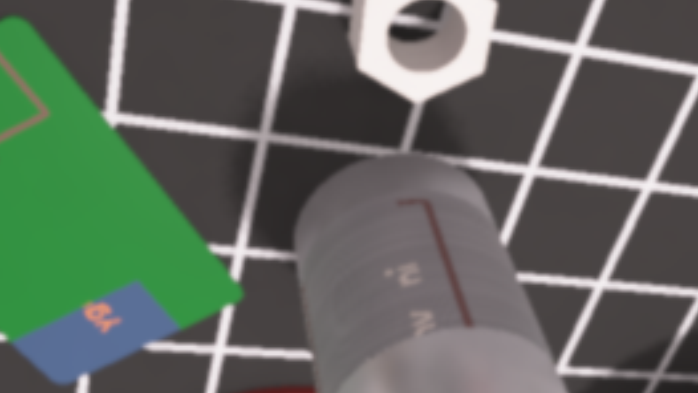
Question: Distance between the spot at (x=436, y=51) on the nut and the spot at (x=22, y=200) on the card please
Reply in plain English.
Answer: approx 9.5 cm

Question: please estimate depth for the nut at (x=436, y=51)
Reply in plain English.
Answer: Looks like 20.4 cm.

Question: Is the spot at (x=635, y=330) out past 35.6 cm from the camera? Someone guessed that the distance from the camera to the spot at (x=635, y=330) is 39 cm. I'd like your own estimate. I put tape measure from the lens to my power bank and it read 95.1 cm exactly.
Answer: No

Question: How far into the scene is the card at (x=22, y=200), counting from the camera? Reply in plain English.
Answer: Roughly 21.7 cm from the viewpoint.

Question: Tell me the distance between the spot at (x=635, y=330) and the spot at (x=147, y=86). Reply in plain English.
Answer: Around 15 cm.

